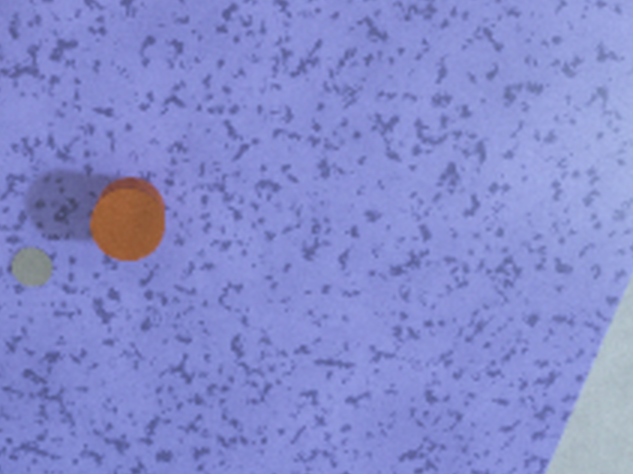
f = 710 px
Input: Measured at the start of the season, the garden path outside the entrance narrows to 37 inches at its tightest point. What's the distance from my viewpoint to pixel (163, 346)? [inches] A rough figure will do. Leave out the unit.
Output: 15
